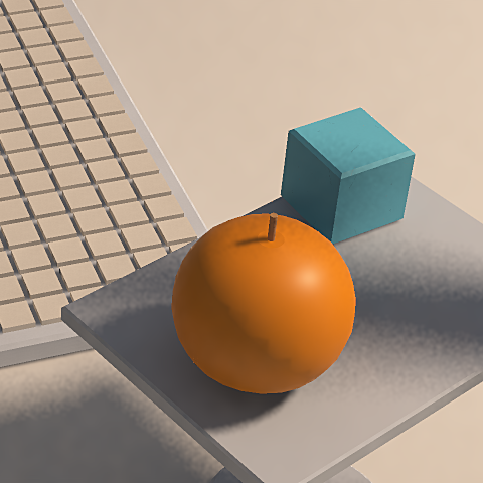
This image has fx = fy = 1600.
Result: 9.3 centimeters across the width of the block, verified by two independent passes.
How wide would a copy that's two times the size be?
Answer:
18.6 centimeters
